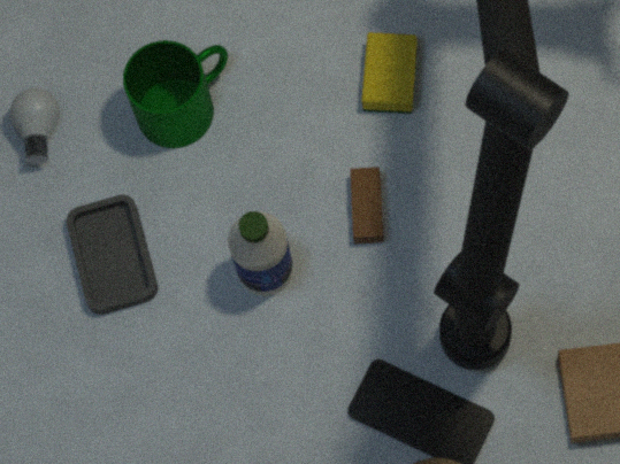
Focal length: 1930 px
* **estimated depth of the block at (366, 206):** 2.1 m
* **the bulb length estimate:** 0.08 m
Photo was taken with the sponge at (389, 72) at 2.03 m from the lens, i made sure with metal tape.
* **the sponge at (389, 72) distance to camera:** 2.03 m
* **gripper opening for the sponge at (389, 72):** 0.05 m
